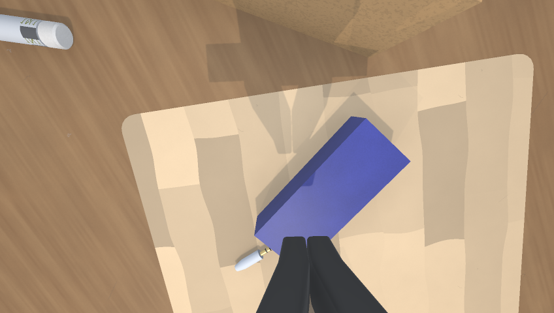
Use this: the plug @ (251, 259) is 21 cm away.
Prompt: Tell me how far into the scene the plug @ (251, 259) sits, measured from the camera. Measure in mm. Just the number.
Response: 210

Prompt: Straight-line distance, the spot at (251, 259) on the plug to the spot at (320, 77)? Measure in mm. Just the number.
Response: 162

